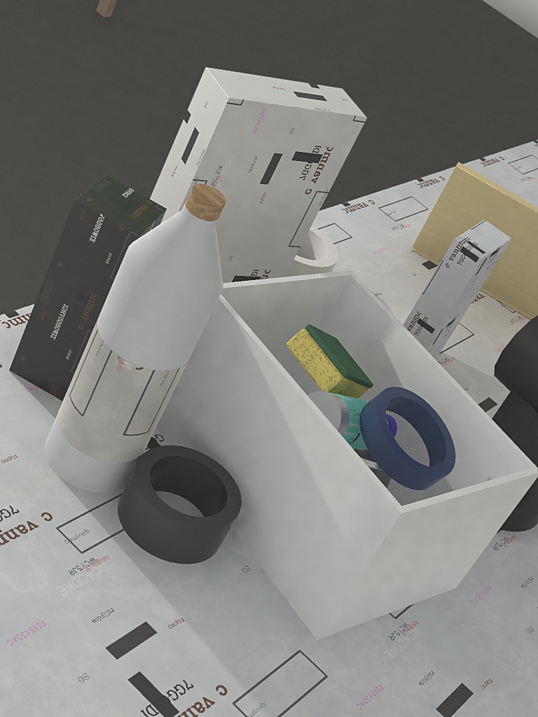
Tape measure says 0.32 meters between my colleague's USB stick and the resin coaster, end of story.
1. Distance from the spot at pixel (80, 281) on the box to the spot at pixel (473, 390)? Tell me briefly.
The distance is about 0.603 meters.
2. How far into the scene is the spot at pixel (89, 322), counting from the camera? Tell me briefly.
1.221 meters from the camera.
